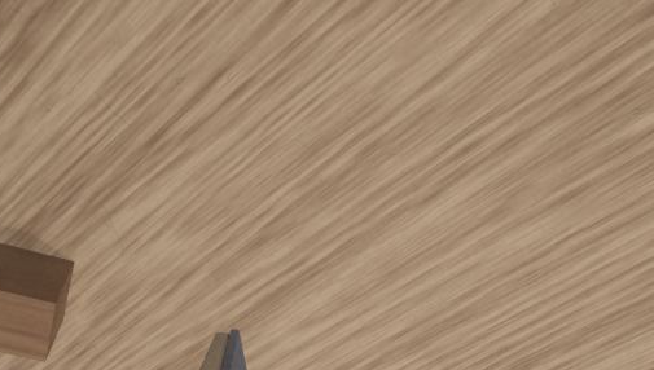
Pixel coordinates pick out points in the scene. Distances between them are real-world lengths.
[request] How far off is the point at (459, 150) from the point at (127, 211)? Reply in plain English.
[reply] Looks like 0.093 metres.
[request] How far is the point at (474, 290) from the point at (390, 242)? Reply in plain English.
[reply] That's roughly 0.033 metres.
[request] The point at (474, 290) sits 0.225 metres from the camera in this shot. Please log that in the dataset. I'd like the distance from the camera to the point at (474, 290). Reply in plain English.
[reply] 0.225 metres.
